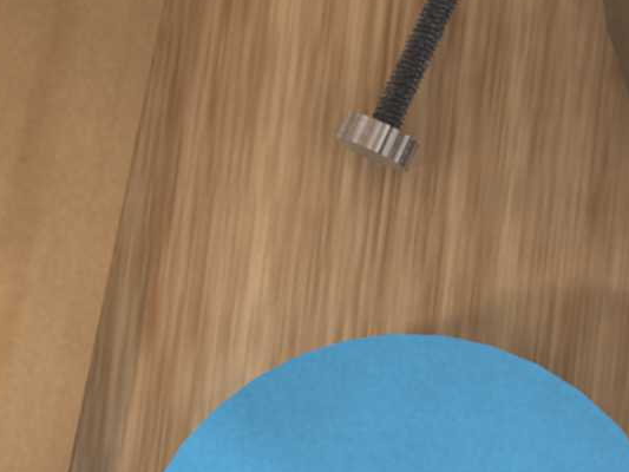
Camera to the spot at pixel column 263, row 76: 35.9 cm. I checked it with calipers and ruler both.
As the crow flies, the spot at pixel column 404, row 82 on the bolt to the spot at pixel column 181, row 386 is 4.2 cm.
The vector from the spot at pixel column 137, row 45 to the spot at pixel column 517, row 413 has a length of 6 cm.
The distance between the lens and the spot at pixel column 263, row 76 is 35.9 cm.
